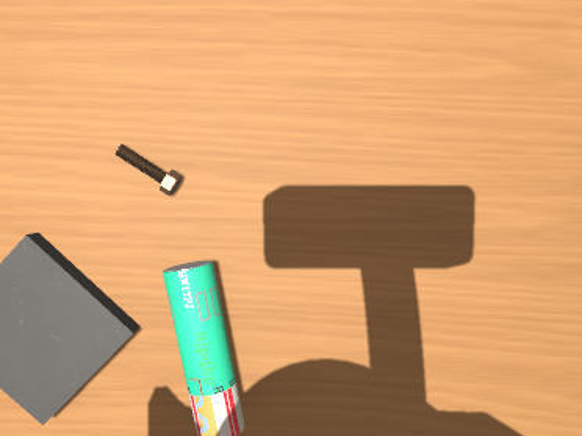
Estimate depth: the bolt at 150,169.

16.9cm

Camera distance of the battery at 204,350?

16.2cm

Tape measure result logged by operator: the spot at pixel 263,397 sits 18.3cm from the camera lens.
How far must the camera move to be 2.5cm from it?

15.8cm

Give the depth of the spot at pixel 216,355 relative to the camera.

16.4cm

